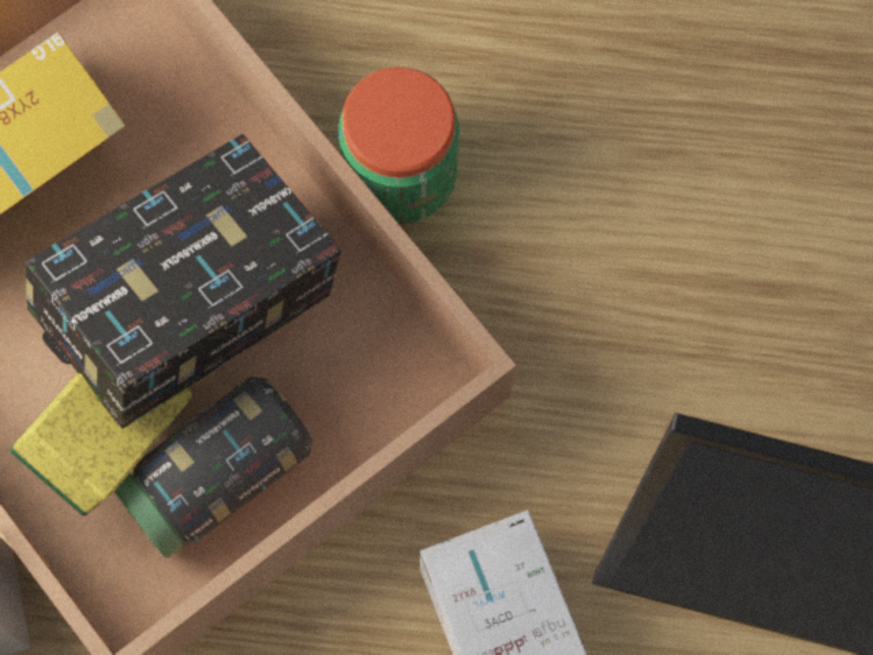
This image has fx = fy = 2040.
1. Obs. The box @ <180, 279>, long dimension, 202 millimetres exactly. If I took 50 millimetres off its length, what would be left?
152 millimetres
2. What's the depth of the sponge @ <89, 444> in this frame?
approximately 1453 millimetres
